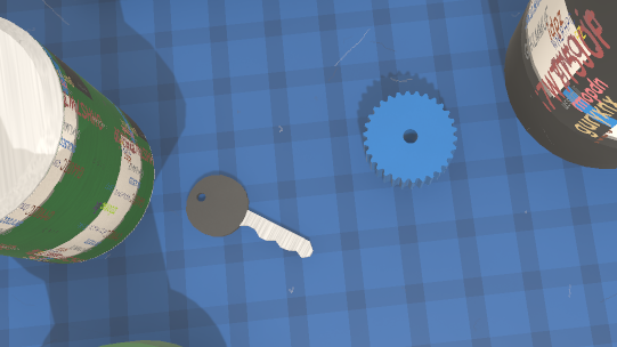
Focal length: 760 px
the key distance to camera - 33.1 centimetres
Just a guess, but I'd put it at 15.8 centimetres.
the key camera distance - 33.1 centimetres
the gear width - 3.9 centimetres
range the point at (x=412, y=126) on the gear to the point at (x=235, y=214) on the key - 8.6 centimetres
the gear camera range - 32.4 centimetres
